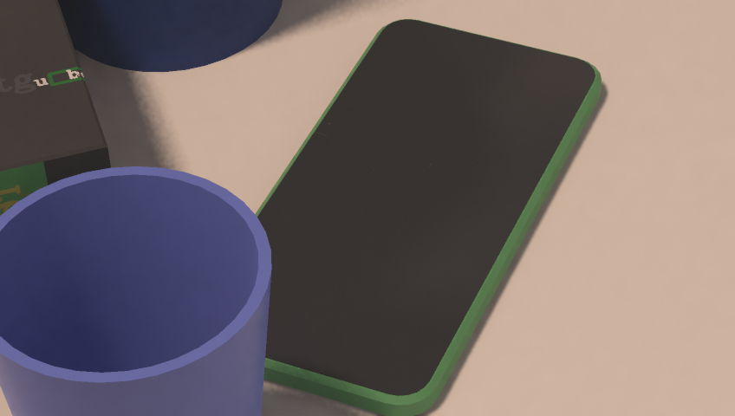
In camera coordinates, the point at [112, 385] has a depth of 47.9 centimetres.
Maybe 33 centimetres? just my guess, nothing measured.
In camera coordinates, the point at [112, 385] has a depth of 47.9 centimetres.
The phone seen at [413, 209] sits 63.5 centimetres from the camera.
